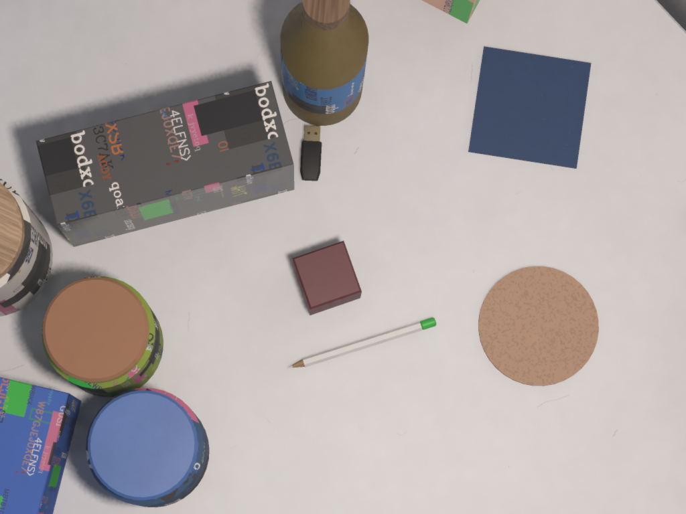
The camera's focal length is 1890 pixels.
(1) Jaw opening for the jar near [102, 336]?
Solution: around 0.08 m
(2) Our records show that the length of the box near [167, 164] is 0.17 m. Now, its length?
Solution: 0.17 m
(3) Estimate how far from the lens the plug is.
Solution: around 1.42 m
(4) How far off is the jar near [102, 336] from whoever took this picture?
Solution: around 1.3 m
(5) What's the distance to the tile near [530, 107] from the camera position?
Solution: around 1.44 m
